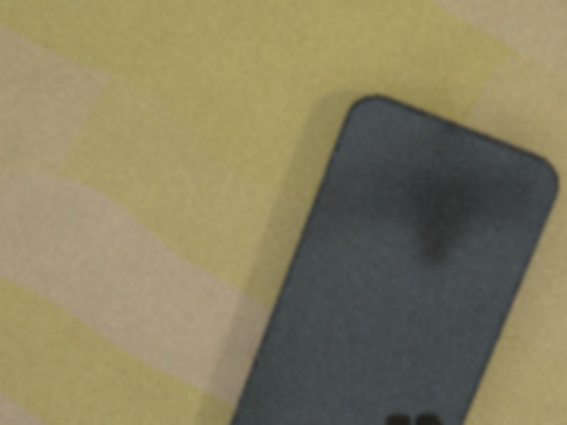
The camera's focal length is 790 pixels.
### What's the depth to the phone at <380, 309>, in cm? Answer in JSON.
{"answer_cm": 26.7}

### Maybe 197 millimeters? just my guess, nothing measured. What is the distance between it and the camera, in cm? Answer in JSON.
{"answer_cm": 26.7}

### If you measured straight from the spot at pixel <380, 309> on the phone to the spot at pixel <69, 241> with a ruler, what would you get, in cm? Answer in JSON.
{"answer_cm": 11.3}

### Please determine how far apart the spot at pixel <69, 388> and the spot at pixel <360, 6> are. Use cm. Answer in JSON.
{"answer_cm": 17.2}

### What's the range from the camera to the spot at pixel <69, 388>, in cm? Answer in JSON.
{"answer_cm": 30.4}

